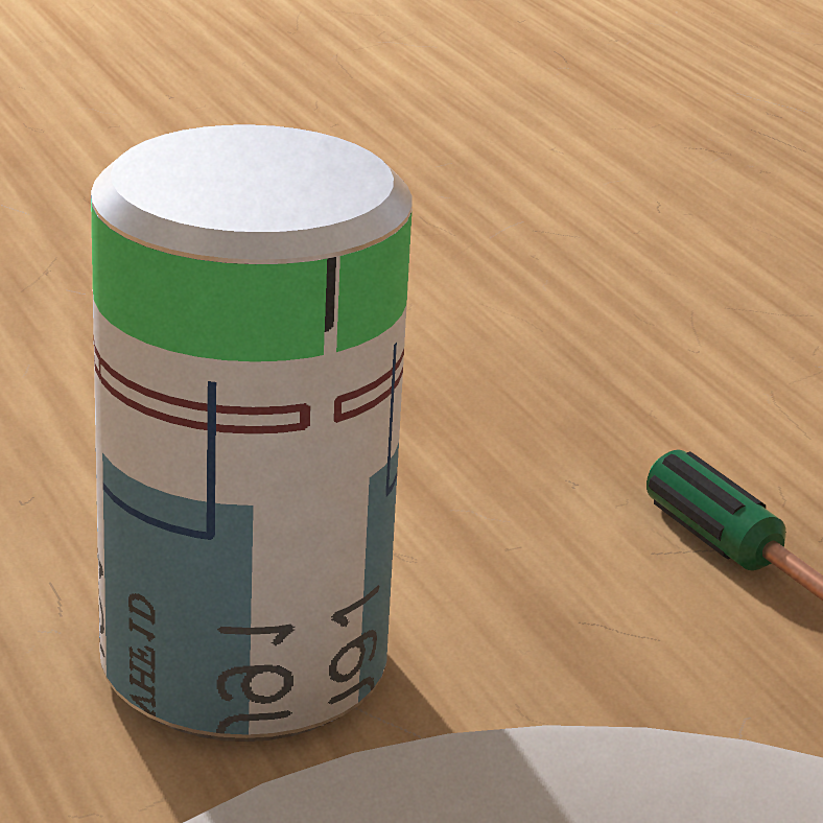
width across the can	64 mm
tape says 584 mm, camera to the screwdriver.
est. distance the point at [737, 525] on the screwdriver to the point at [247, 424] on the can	173 mm
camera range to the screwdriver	584 mm
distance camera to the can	468 mm
